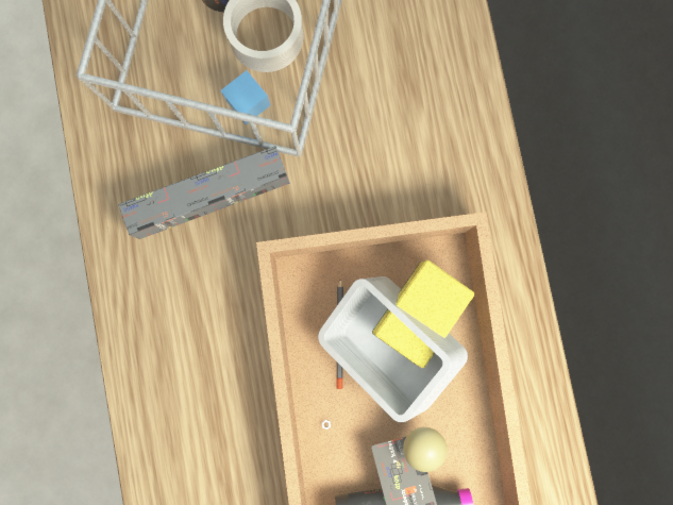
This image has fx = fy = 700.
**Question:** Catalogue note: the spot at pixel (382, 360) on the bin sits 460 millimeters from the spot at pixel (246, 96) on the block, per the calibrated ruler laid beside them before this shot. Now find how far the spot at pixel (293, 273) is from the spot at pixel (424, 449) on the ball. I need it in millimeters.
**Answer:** It comes to 337 millimeters.

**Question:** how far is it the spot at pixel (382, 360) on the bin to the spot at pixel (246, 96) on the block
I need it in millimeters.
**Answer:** Based on your figure, 460 millimeters.

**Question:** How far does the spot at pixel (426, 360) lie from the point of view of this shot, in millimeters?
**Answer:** That's 990 millimeters.

